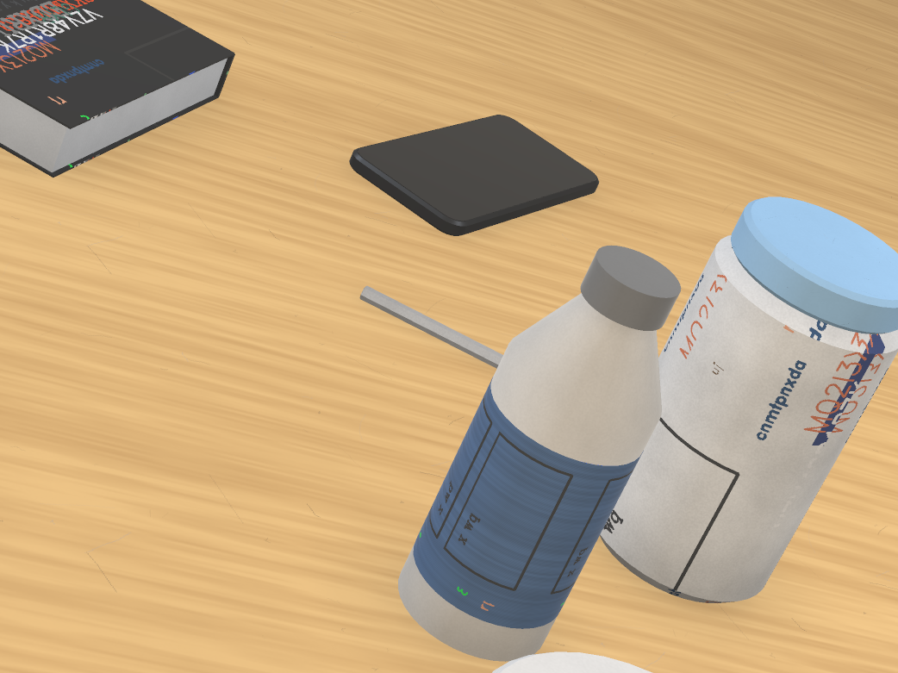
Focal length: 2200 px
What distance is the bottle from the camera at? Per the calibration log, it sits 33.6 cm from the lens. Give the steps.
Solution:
Distance from the camera = 33.6 cm (your figure)
There's nothing to calculate: the depth is 33.6 cm.
